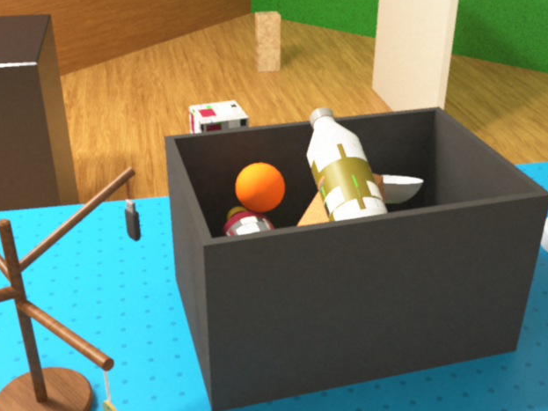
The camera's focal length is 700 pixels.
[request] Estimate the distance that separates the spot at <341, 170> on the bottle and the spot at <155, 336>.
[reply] Approximately 0.322 m.
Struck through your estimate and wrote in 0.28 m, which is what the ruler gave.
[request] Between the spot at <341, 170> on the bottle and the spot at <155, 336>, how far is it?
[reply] 0.28 m, going by the figure you gave.
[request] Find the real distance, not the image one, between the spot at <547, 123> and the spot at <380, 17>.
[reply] It comes to 0.844 m.
